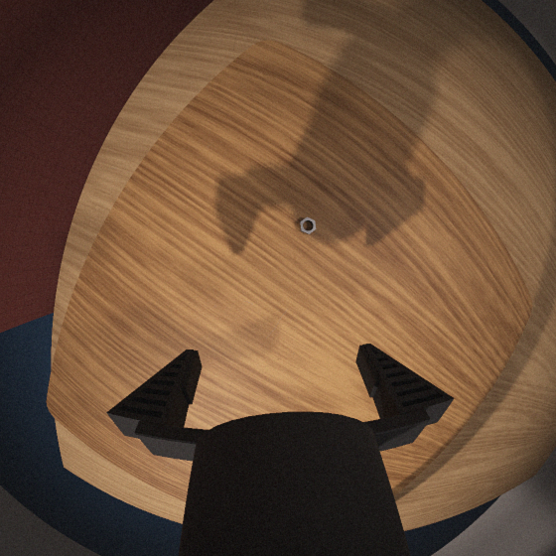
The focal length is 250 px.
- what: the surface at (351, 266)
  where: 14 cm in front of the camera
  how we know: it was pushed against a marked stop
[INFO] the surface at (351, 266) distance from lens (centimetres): 14
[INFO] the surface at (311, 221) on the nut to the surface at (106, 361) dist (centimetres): 16.3
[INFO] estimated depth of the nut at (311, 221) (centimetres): 13.2
